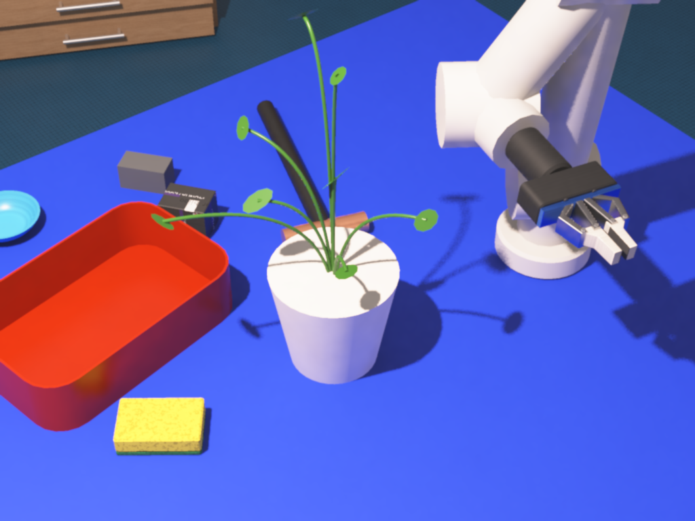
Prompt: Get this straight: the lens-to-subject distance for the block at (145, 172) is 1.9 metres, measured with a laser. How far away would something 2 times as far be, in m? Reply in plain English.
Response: That would be 3.8 metres.

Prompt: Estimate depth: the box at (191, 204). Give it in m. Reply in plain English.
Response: Seen from the camera, the box at (191, 204) lies at a depth of 1.8 metres.

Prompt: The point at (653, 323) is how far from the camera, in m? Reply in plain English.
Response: Relative to the camera, the point at (653, 323) sits at a depth of 1.7 metres.

